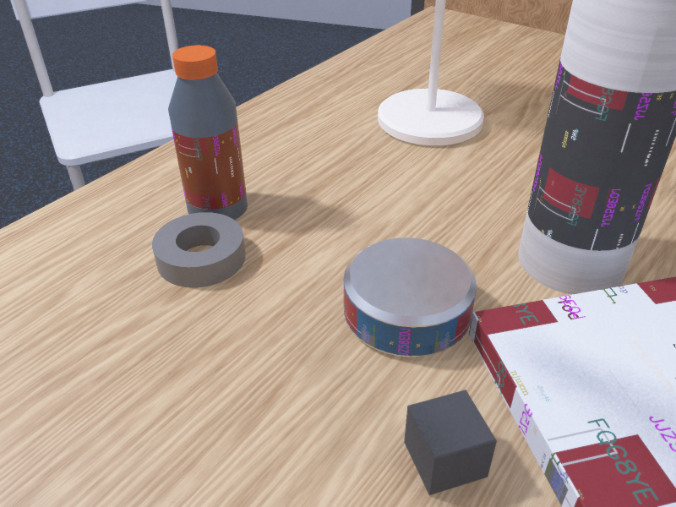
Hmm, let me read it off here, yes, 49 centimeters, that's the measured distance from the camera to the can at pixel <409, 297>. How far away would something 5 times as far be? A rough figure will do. 245 centimeters
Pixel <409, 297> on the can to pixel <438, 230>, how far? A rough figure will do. 16 centimeters
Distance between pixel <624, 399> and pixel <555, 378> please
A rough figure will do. 5 centimeters
